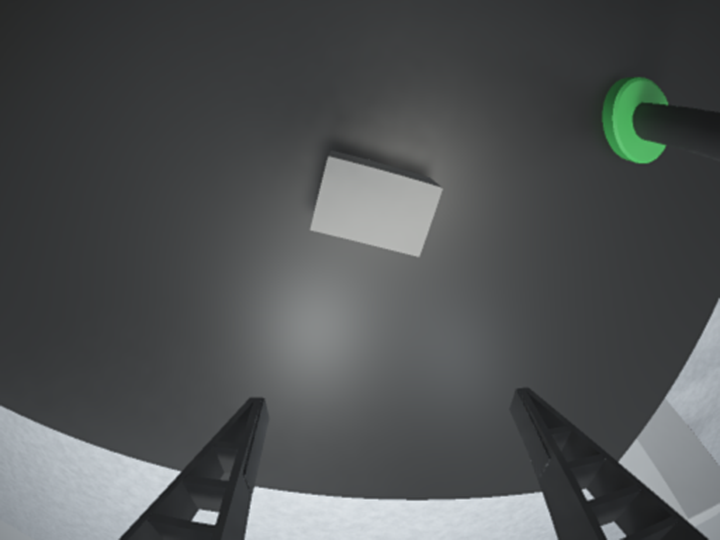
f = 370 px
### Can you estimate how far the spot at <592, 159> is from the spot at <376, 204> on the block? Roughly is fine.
approx. 0.23 metres

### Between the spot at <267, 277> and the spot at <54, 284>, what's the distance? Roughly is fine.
approx. 0.29 metres

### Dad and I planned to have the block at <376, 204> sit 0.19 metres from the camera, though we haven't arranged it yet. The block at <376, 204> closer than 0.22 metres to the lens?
no

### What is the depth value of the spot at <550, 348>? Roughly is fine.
approx. 0.41 metres

